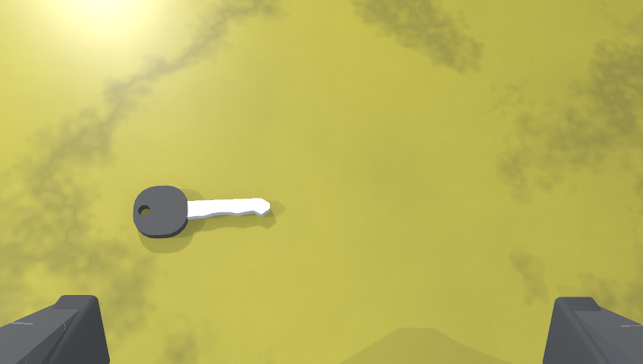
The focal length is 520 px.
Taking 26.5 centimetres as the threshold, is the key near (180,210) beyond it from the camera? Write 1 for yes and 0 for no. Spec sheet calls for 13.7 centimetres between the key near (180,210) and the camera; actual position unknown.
0
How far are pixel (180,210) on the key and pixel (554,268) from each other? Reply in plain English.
Roughly 13.4 centimetres in a straight line.
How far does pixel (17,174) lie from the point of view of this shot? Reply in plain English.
Approximately 18.2 centimetres.
